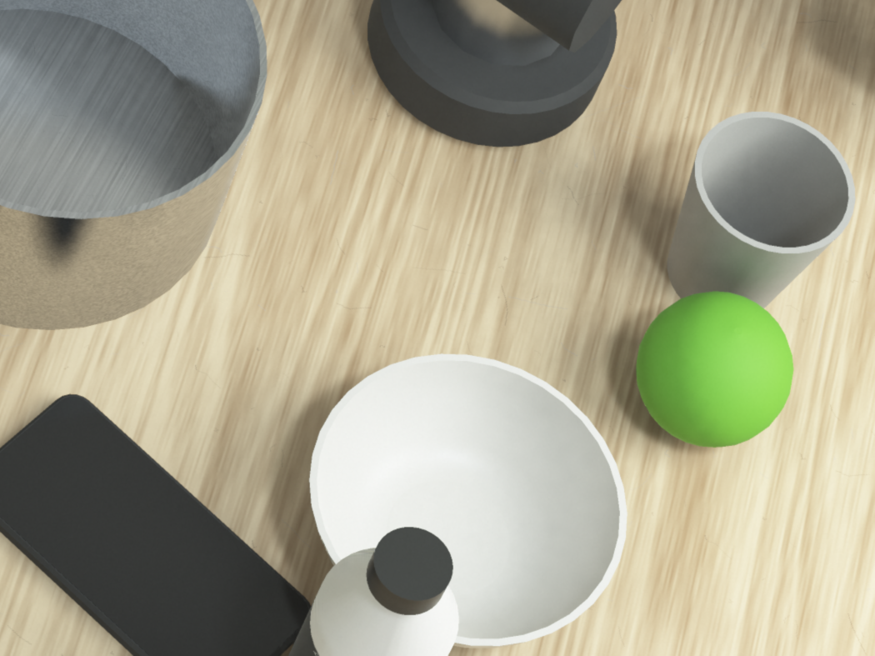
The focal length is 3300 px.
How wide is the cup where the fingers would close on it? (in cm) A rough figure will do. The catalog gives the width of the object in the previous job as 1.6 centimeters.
Around 7 centimeters, I'd say.
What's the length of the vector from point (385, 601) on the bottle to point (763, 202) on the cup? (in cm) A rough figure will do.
35 centimeters or so.
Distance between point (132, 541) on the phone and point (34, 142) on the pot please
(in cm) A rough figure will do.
Somewhere around 20 centimeters.
